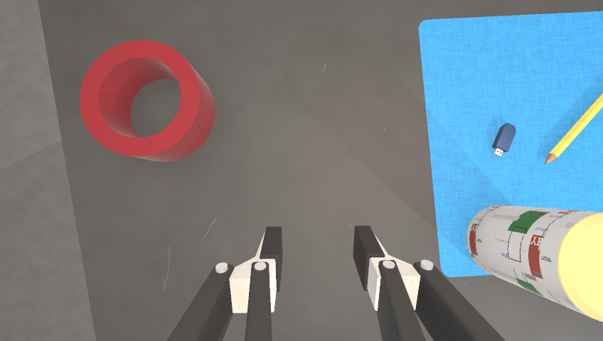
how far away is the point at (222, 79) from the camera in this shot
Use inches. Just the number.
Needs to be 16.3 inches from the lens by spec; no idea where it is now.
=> 11.9
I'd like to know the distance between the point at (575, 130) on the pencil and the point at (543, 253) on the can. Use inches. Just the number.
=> 7.2
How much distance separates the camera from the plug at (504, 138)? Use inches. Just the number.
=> 11.5
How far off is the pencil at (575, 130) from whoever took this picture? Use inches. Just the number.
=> 11.5
